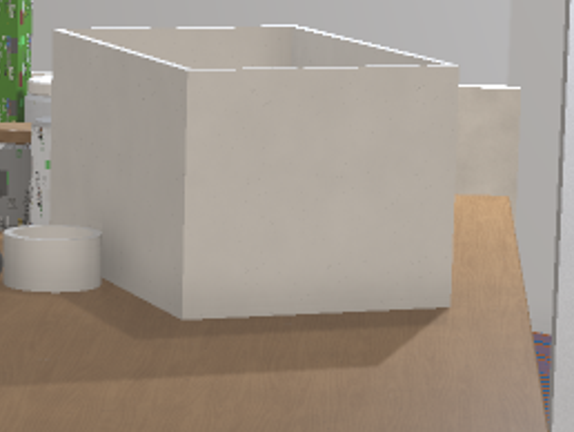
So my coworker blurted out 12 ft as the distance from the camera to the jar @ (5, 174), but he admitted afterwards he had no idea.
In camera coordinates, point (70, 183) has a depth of 9.6 ft.
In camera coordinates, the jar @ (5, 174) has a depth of 10.1 ft.
